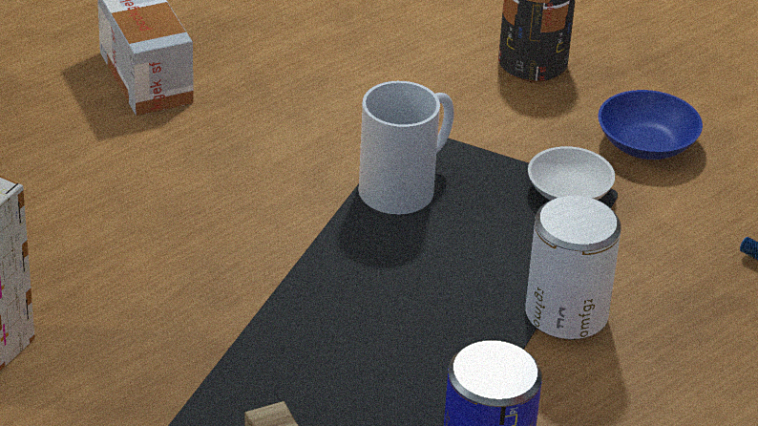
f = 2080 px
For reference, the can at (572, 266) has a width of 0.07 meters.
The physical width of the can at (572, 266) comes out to 0.07 meters.
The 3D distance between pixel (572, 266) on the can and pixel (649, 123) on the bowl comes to 0.34 meters.
